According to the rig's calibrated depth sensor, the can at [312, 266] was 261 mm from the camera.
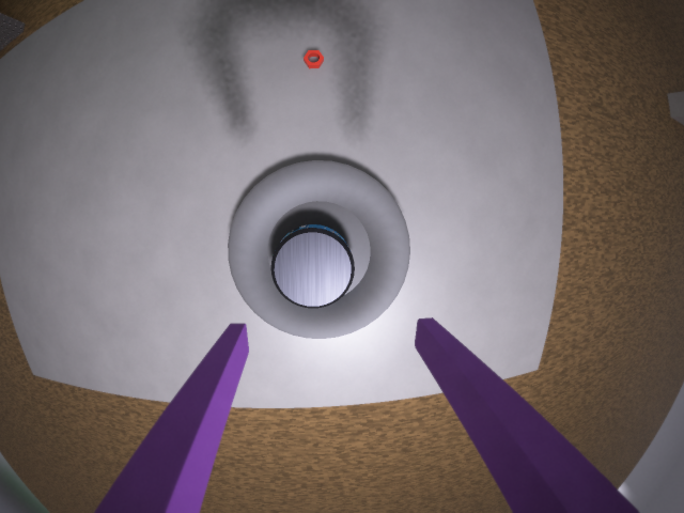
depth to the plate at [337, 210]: 282 mm
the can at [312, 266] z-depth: 261 mm
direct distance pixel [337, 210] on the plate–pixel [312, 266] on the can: 61 mm
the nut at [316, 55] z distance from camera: 244 mm
